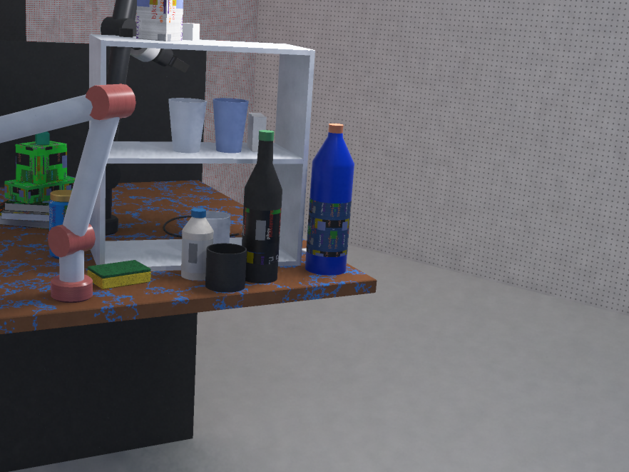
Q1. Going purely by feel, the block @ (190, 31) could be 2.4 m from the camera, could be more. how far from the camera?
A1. 1.85 m

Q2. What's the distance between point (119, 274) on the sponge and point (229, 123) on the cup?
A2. 0.39 m

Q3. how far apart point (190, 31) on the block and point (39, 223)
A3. 0.59 m

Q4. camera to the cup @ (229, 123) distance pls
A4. 1.84 m

